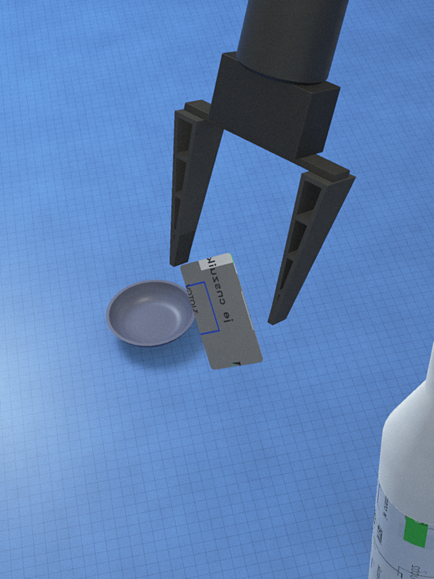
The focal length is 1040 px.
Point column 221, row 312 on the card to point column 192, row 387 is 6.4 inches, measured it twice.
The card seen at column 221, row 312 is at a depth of 33.6 inches.
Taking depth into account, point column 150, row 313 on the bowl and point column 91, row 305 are 2.6 inches apart.
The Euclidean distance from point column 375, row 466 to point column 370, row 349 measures 5.4 inches.
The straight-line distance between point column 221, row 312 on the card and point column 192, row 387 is 6.4 inches.
